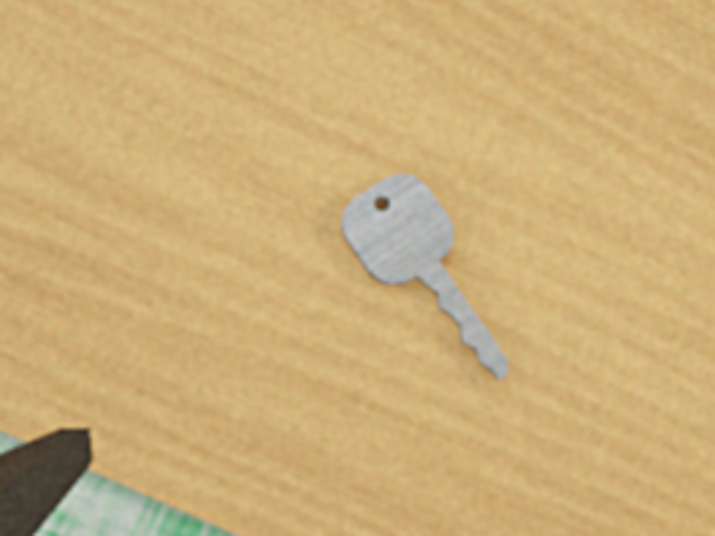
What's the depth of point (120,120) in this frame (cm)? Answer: Roughly 21.4 centimeters.
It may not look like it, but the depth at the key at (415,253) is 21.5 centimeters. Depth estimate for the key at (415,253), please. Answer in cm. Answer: 21.5 centimeters from the camera.
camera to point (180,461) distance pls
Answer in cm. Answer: Depth: 20.4 centimeters.
